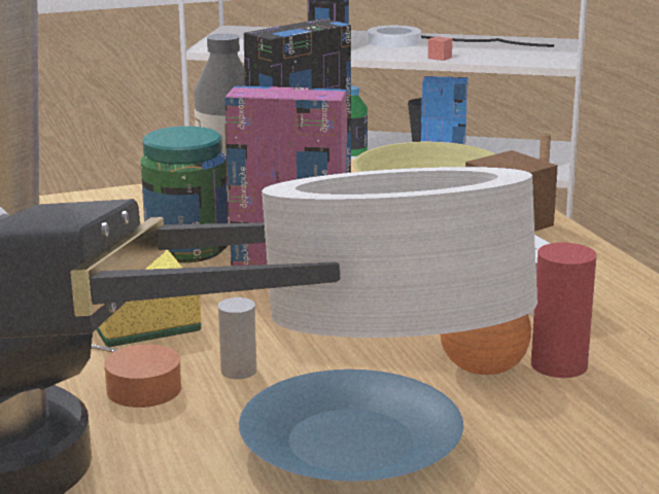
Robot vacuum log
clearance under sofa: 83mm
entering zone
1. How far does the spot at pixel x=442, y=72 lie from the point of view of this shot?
4421mm
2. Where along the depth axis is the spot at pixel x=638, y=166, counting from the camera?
3411mm
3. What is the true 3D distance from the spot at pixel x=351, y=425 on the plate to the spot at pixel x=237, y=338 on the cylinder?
110mm
